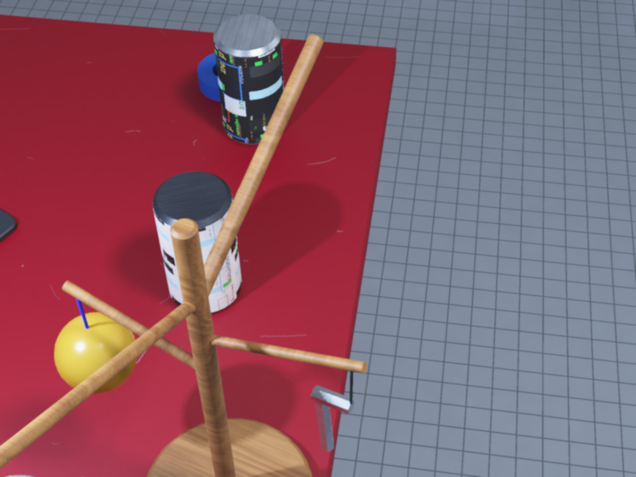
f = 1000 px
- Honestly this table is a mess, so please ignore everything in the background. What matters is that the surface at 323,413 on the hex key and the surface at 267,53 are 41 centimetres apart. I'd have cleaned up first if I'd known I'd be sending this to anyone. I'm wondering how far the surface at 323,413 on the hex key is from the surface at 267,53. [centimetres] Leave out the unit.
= 41
